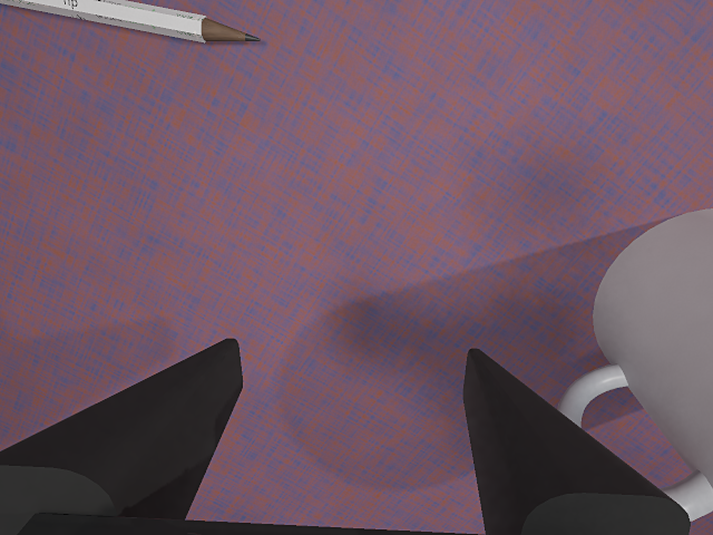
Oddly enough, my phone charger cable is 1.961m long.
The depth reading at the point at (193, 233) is 0.208m.
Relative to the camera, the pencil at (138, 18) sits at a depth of 0.169m.
